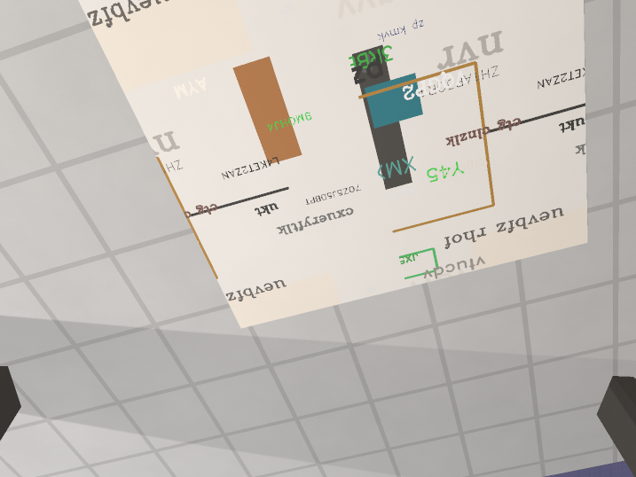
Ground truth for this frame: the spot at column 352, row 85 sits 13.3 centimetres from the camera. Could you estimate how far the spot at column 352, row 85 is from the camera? 13.3 centimetres
